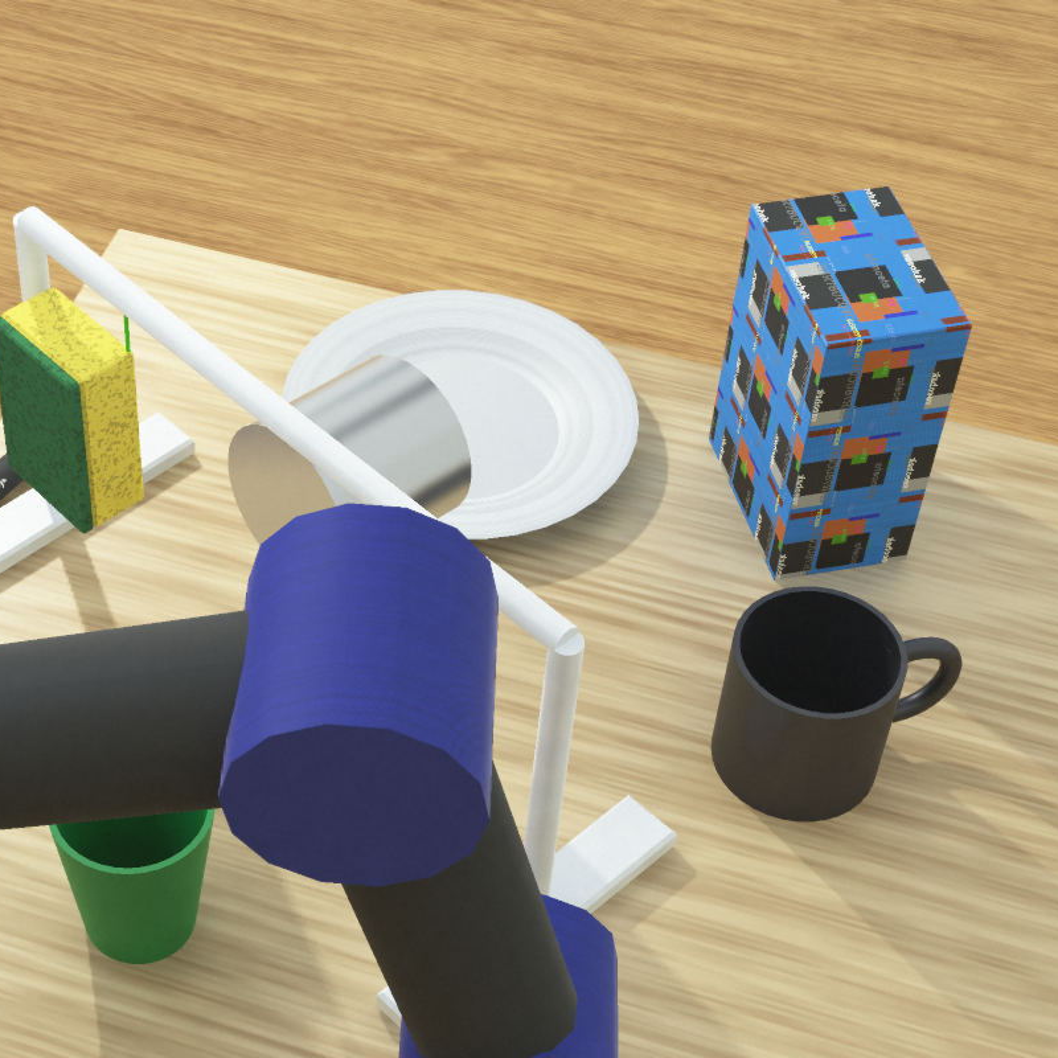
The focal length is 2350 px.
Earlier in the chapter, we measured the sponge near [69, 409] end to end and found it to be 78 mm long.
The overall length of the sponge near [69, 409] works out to 78 mm.
